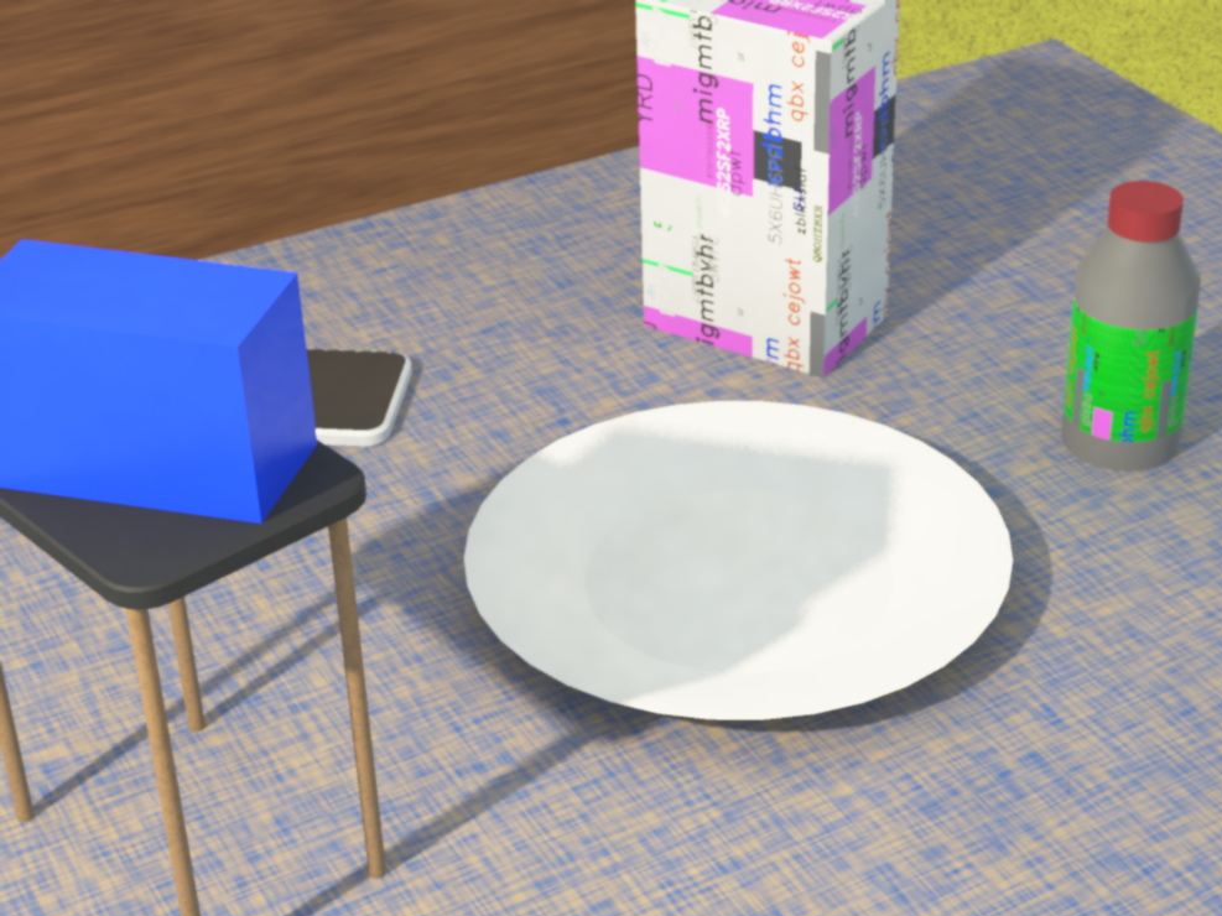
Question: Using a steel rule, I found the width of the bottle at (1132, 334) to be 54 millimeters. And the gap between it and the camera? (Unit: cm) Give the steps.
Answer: Actual size ≈ 5.4 cm (given)
Edges: (1072, 319), (1193, 332)
Size in the image = sqrt((1193 - 1072)^2 + (332 - 319)^2) = 122 px
Focal length ≈ 2390 px
Distance = focal length * actual size / size in the image = 2390 * 5.4 / 122 = 105.8 cm
